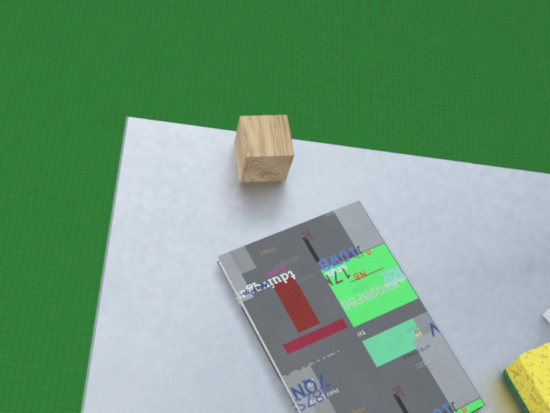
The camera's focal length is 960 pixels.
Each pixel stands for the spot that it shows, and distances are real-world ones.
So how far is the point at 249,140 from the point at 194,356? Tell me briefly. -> 17.9 centimetres or so.
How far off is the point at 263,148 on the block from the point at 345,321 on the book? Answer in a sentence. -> It comes to 15.3 centimetres.
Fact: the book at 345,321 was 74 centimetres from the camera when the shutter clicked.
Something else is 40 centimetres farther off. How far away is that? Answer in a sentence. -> It works out to 114 centimetres.
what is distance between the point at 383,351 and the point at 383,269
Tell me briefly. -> Straight line: 7 centimetres.
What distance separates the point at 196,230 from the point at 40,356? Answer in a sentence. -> It comes to 97.2 centimetres.
